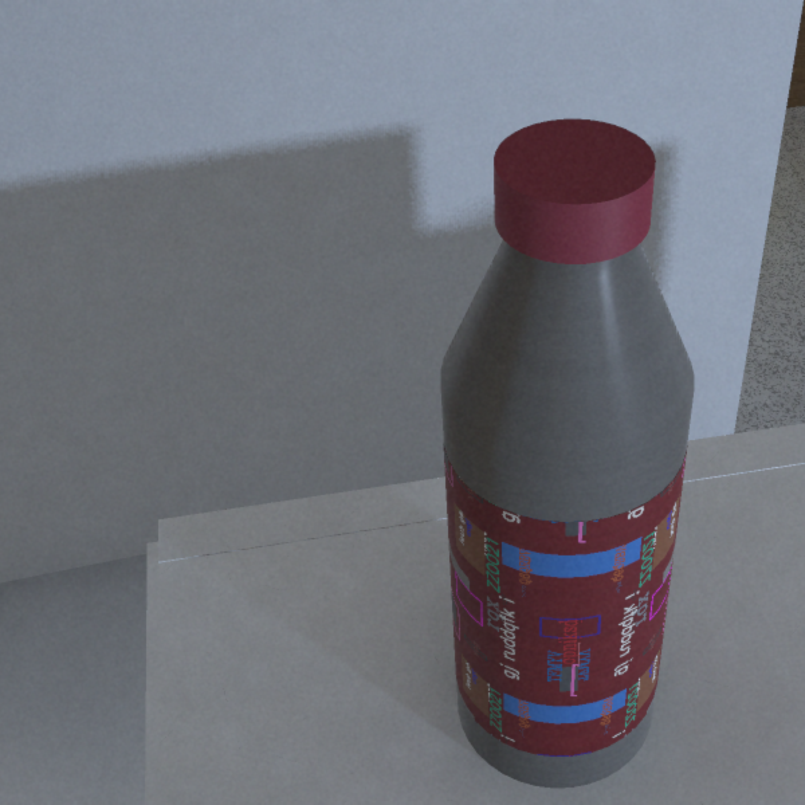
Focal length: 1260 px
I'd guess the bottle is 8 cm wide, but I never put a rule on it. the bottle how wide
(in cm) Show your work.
Distance from the camera ≈ 26.8 cm
Edges: (445, 459), (686, 447)
Size in pixels = sqrt((686 - 445)^2 + (459 - 447)^2) = 241 px
True size = distance from the camera * size in pixels / focal length = 26.8 * 241 / 1260 = 5.1 cm
